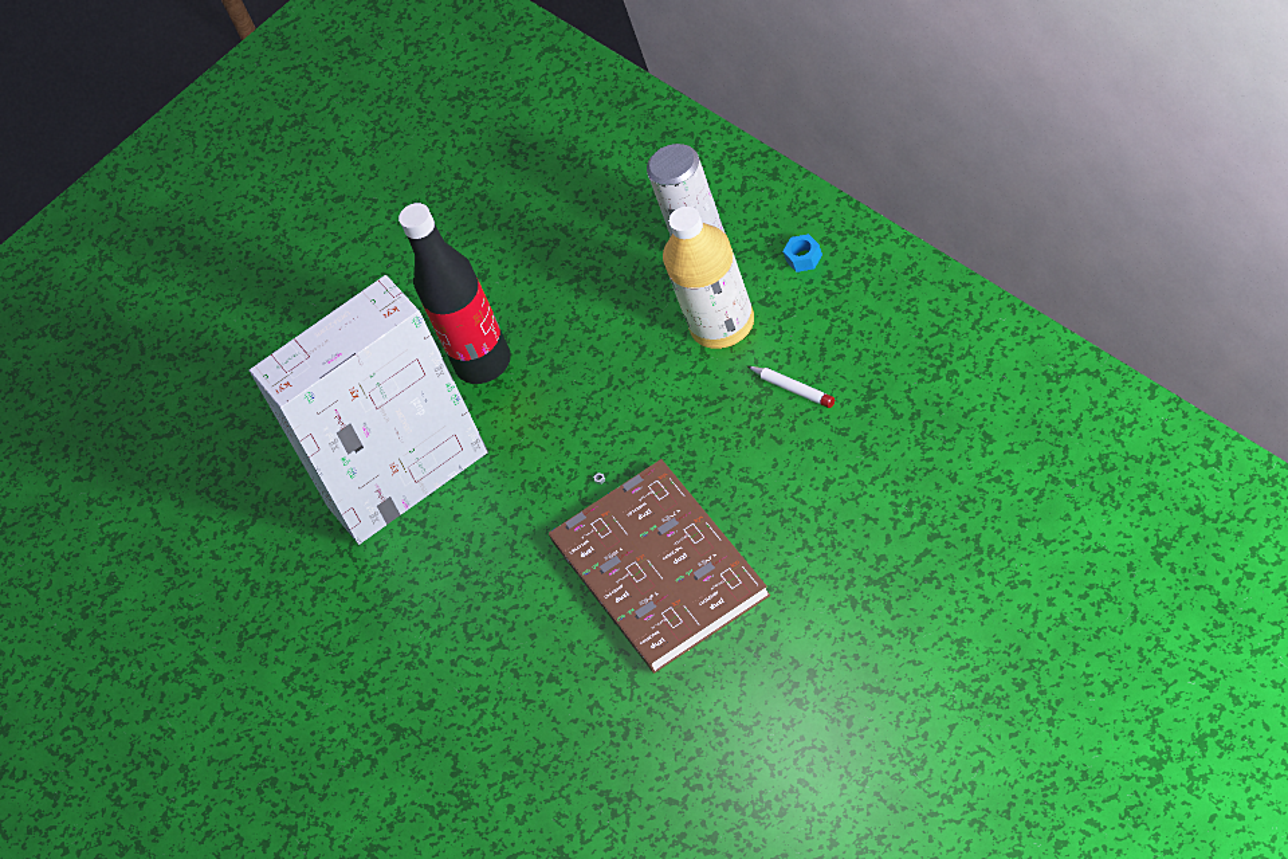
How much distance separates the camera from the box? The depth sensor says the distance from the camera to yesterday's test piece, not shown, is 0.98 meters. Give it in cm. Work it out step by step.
Real size ≈ 16.4 cm
Edges: (301, 459), (443, 360)
Apparent size = √((443 − 301)² + (459 − 360)²) = 173 px
Focal length ≈ 2990 px
Distance = focal length × real size / apparent size = 2990 × 16.4 / 173 = 283.4 cm
